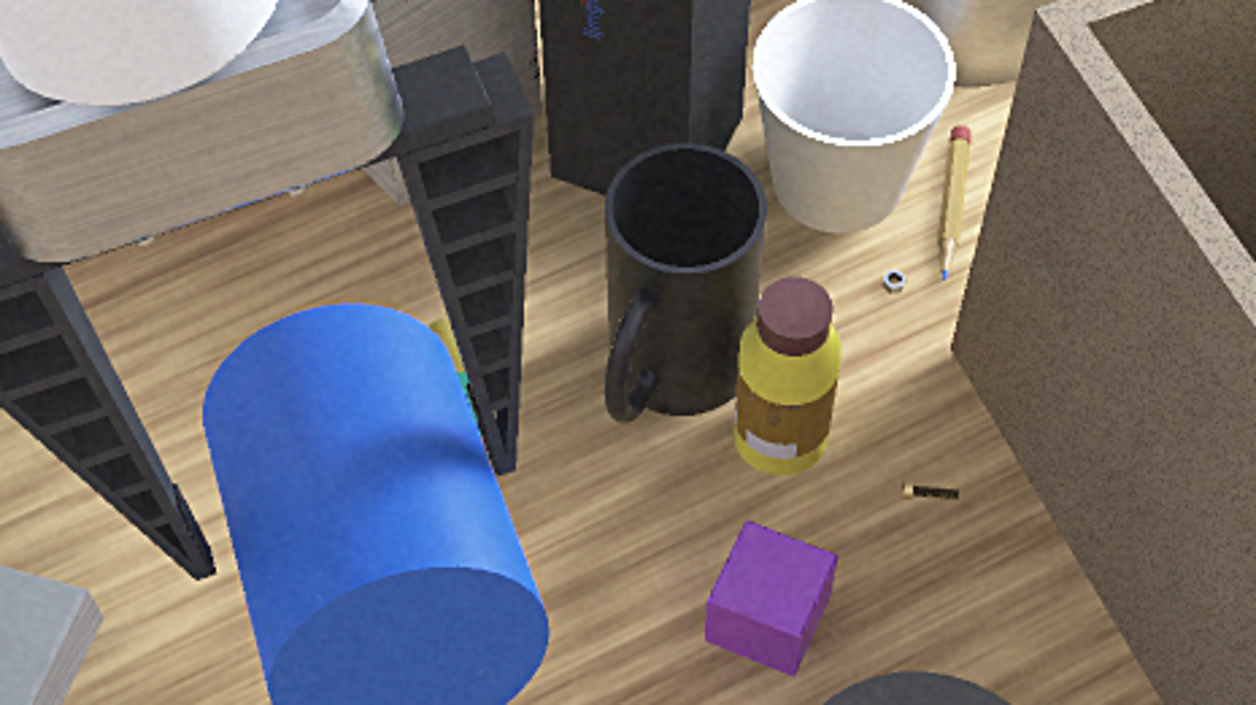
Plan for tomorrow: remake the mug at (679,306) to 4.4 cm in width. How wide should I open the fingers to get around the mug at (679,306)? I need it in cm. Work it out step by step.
Distance ≈ 79.8 cm
Opposite edges: (609, 283), (760, 283)
Size in pixels = 760 - 609 = 151 px
Focal length ≈ 1920 px
Real size = distance * size in pixels / focal length = 79.8 * 151 / 1920 = 6.3 cm
